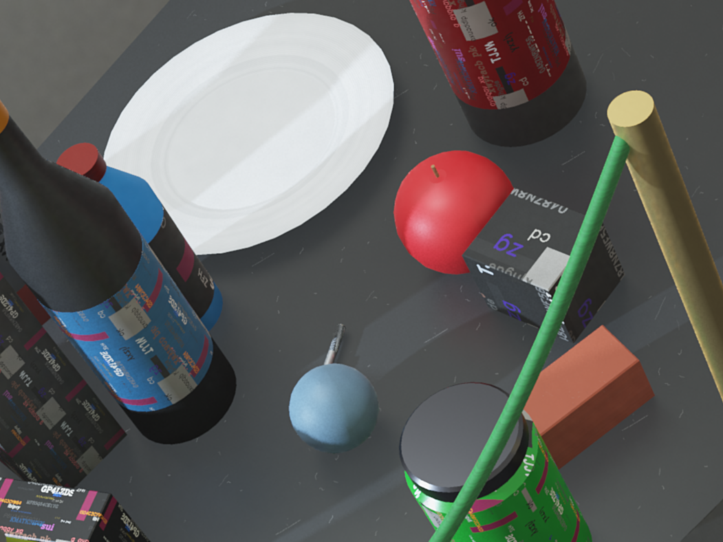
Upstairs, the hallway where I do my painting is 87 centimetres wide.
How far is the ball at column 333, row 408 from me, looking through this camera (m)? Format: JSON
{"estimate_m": 1.33}
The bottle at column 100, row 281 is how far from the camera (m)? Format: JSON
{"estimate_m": 1.31}
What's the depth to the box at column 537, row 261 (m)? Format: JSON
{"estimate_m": 1.34}
